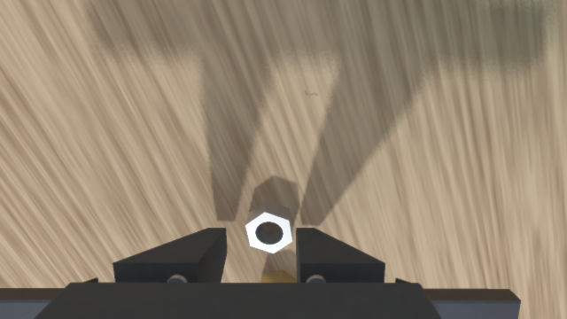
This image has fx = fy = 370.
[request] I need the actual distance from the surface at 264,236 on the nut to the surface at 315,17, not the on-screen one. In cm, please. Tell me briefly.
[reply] 8.1 cm
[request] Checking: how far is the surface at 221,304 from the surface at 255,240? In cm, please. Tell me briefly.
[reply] approx 6.1 cm
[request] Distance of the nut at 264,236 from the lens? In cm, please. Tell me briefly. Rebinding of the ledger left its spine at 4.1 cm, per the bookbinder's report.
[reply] It's roughly 14.1 cm from the lens.
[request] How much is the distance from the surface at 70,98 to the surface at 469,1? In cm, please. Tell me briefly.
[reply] Approximately 13.2 cm.
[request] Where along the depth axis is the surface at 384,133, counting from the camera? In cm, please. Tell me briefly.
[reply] I'd say 12.6 cm.
